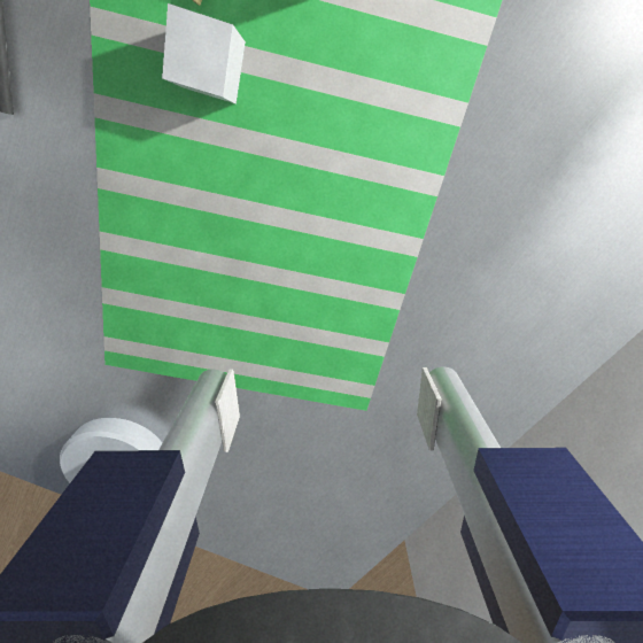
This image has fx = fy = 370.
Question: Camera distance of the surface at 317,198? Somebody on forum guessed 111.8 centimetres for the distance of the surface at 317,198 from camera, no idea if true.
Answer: 24.9 centimetres, roughly.

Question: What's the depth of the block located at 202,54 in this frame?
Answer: Looks like 18.8 centimetres.

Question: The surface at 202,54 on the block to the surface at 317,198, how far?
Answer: It's about 9.9 centimetres.

